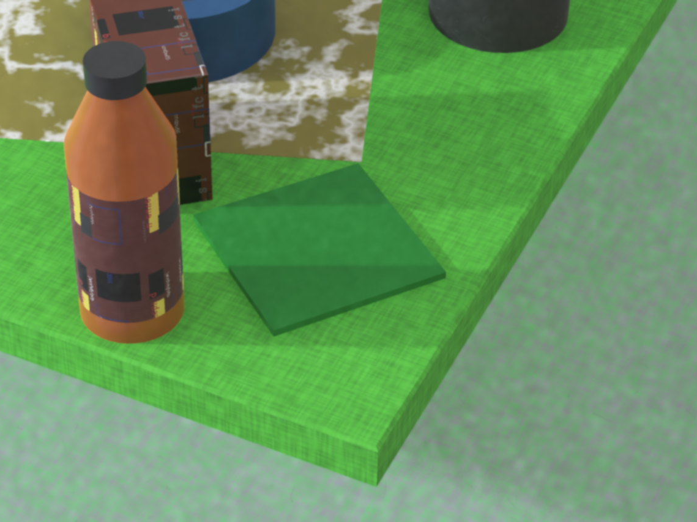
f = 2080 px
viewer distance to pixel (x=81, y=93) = 124 cm
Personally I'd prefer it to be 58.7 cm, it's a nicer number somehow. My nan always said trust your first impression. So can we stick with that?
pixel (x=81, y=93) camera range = 124 cm
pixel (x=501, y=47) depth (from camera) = 127.5 cm
